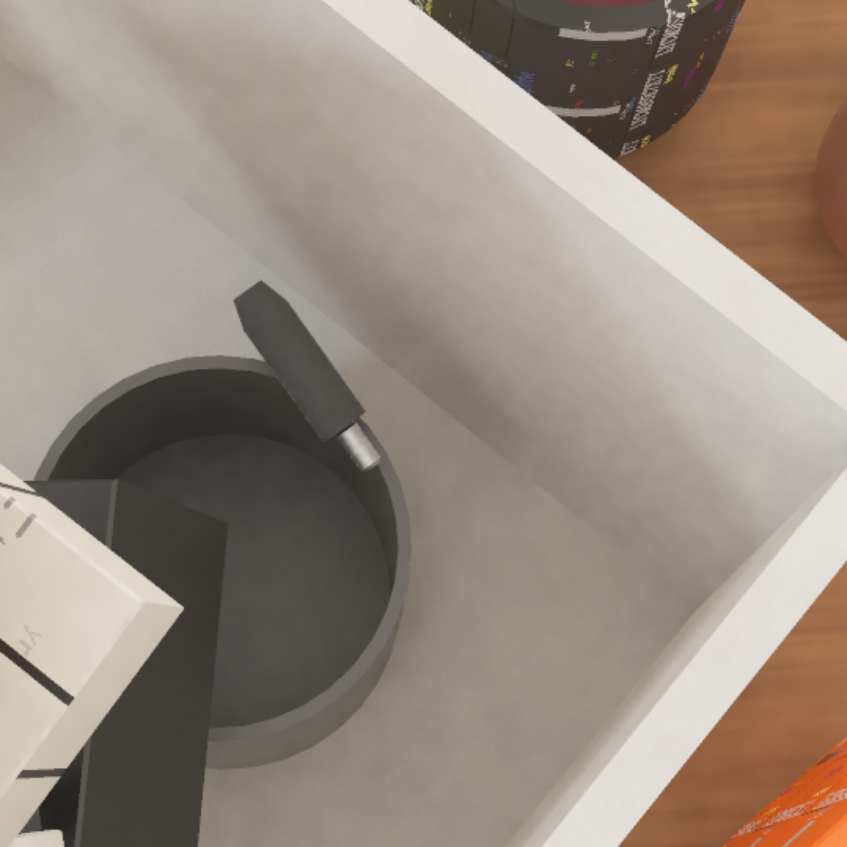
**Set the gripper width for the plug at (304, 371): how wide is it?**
11 millimetres

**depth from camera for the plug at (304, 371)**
573 millimetres

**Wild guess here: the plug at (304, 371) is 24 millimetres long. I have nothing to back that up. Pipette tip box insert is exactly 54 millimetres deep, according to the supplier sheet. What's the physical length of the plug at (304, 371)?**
48 millimetres

